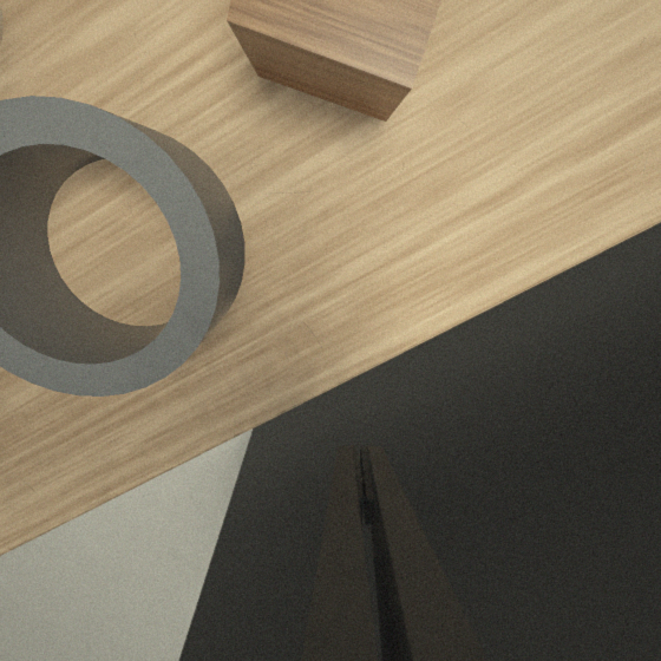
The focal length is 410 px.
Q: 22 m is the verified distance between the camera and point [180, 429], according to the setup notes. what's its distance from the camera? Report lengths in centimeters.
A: 22 m can't be right. It looks like about 21.7 cm.
